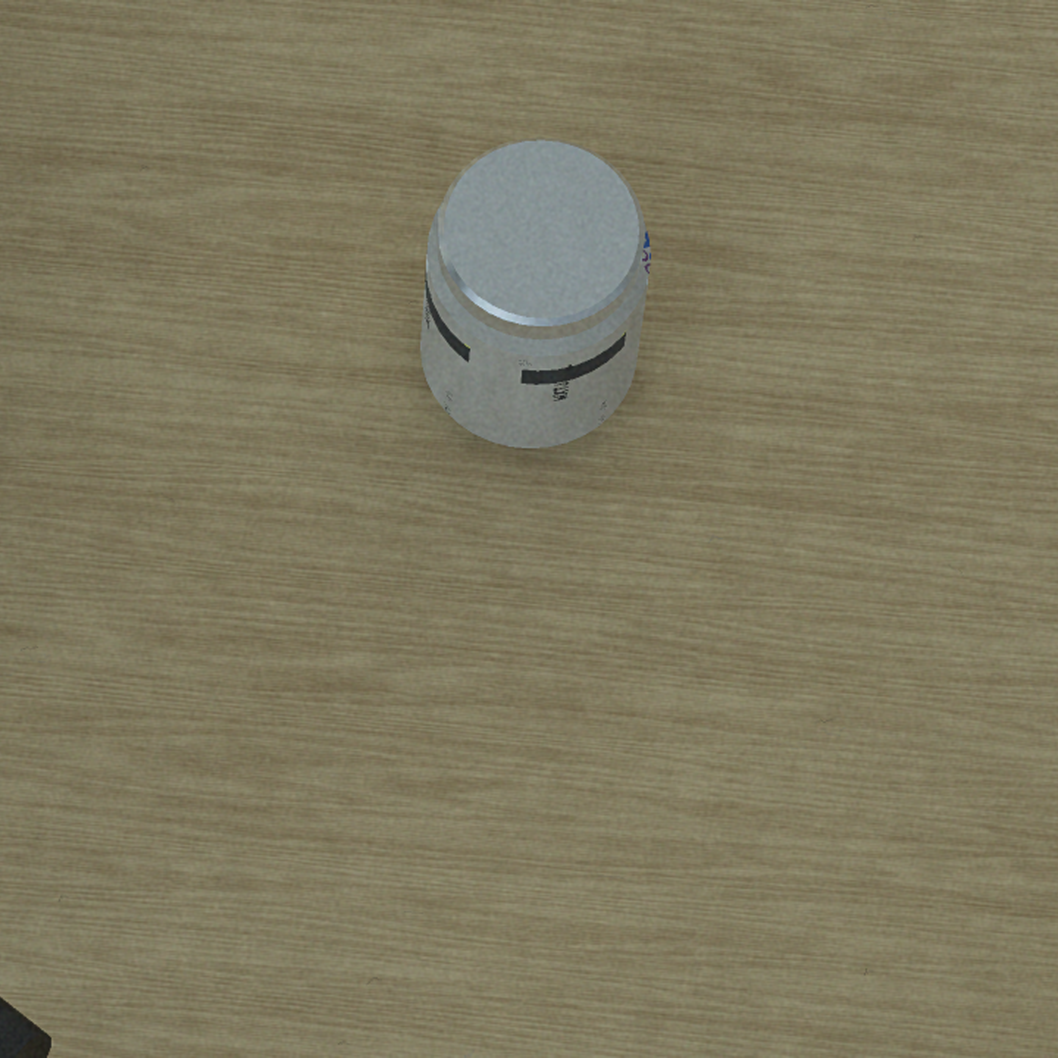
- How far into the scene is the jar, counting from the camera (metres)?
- Approximately 2.38 m.
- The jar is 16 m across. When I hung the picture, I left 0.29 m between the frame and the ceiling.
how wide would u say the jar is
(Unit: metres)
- Roughly 0.07 m. The 16 m figure must have the wrong number or unit.
